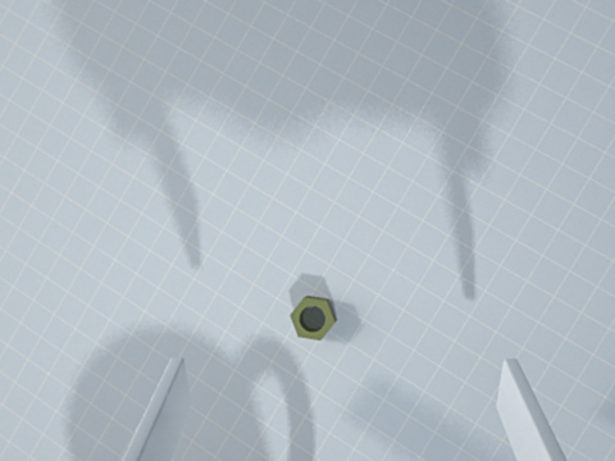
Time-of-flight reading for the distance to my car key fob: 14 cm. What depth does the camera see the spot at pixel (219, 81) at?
I'd say 22.2 cm.
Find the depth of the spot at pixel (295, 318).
Depth: 20.4 cm.
